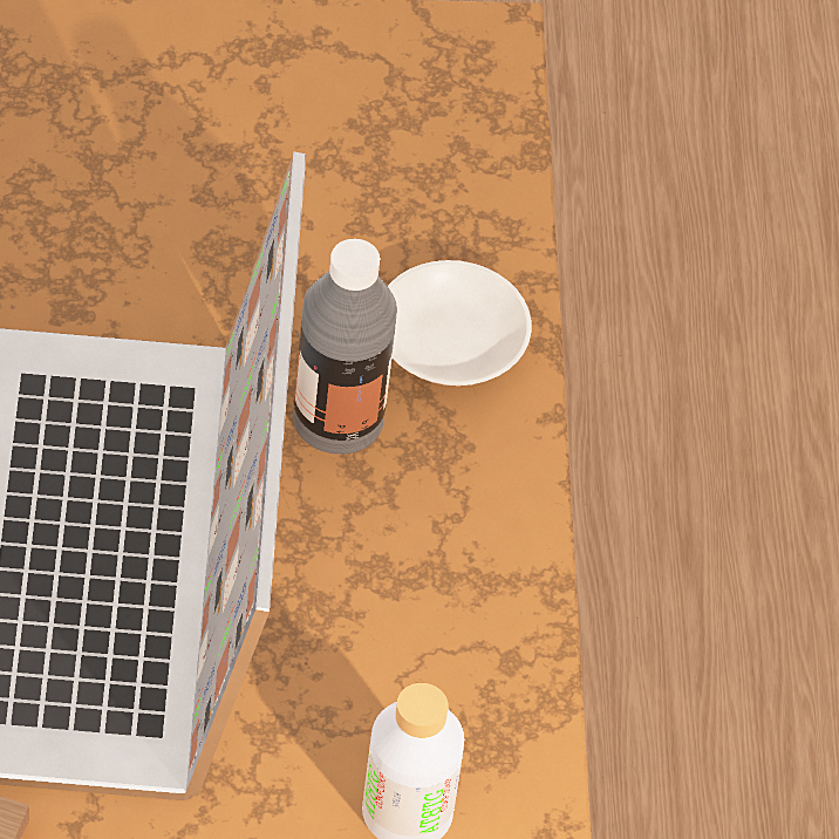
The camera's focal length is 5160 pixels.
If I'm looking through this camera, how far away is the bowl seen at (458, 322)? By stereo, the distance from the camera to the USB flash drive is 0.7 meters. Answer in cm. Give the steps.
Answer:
Actual size ≈ 8.6 cm
Endpoints: (395, 325), (529, 319)
Size in the image = √((529 − 395)² + (325 − 319)²) = 134 px
Depth = focal length × actual size ÷ size in the image = 5160 × 8.6 ÷ 134 = 331.2 cm
